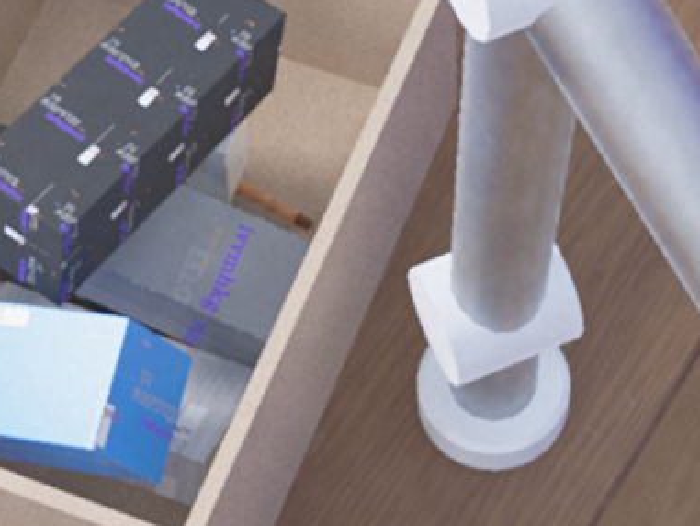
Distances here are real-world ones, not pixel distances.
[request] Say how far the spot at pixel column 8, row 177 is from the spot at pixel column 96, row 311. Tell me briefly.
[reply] Just about 0.7 feet.
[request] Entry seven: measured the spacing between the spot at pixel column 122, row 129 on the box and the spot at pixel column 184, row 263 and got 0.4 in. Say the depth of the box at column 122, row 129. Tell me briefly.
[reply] Estimated at 4.4 feet.
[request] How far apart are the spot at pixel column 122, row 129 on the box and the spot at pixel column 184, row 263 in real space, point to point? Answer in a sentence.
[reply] About 0.4 feet, going by the photo. Is 0.4 in a typo?
